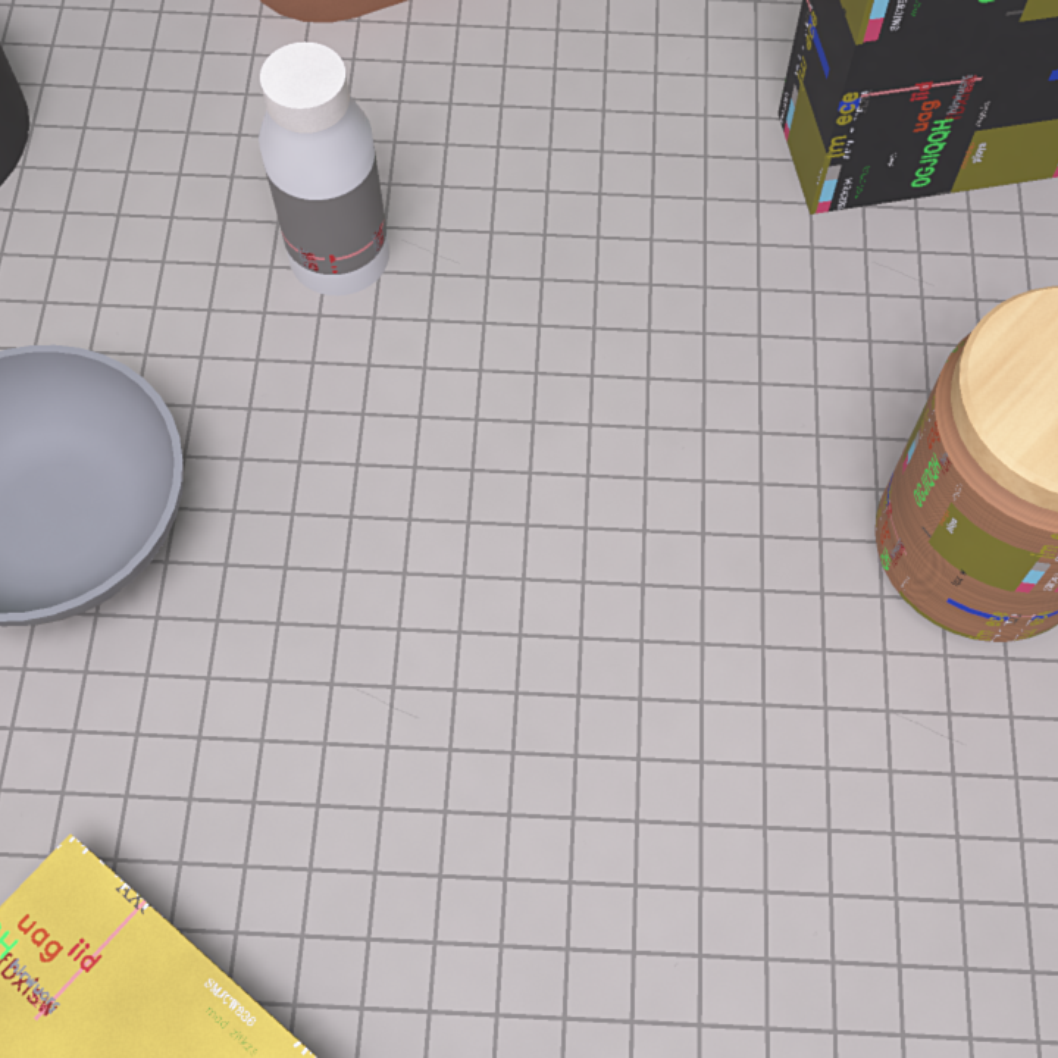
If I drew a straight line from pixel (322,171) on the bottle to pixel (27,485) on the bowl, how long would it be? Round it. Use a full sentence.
The direct distance between pixel (322,171) on the bottle and pixel (27,485) on the bowl works out to 17 cm.
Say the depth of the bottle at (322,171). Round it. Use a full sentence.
The distance between the lens and the bottle at (322,171) is 55 cm.
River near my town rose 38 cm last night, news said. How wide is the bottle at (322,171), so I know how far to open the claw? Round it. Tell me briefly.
The bottle at (322,171) measures 4 cm across.
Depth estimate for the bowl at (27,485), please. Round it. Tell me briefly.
The scene depth at the bowl at (27,485) is 57 cm.
